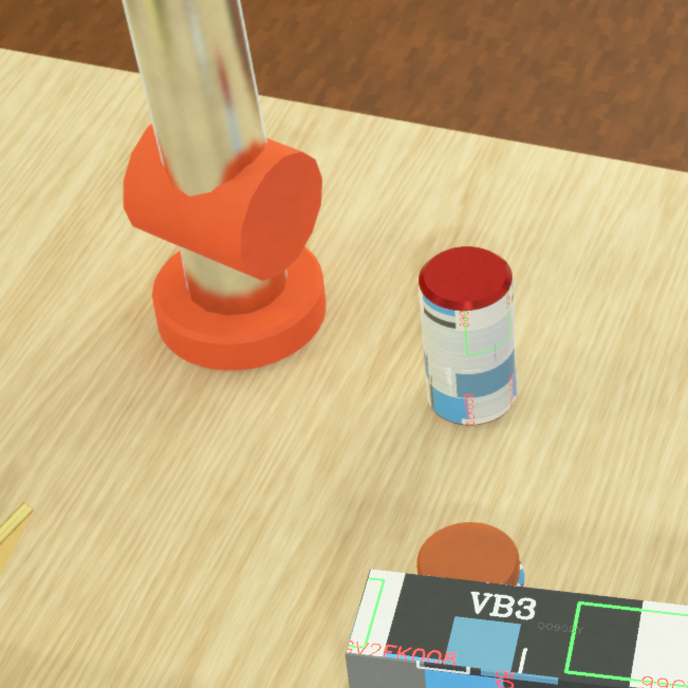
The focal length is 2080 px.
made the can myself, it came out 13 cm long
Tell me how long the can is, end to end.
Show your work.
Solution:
Real size ≈ 13.0 cm (as stated)
There's nothing to calculate: the length is 13.0 cm.
